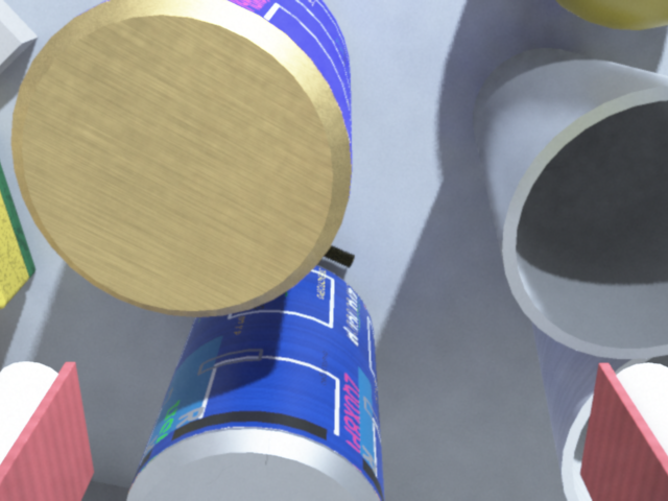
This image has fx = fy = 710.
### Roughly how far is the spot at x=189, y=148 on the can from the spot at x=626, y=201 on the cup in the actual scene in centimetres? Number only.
14.1

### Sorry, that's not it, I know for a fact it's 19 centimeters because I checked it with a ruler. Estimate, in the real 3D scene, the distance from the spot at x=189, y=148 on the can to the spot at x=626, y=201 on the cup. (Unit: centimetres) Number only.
19

